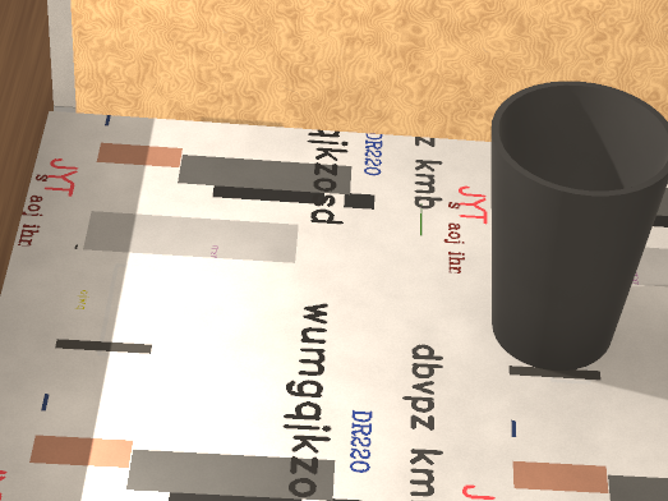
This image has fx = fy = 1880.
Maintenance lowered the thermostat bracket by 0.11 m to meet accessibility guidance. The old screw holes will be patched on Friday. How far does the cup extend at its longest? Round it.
0.12 m
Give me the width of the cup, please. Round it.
0.06 m
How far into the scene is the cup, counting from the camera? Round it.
0.74 m
